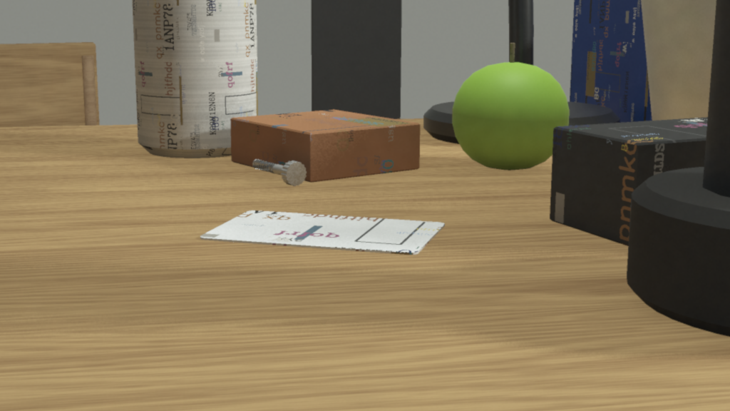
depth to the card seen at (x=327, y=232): 0.419 m
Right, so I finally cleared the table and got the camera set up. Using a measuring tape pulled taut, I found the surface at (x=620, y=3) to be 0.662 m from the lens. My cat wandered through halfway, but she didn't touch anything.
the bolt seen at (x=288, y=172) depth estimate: 0.476 m
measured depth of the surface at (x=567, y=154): 0.396 m
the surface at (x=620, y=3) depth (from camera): 0.662 m
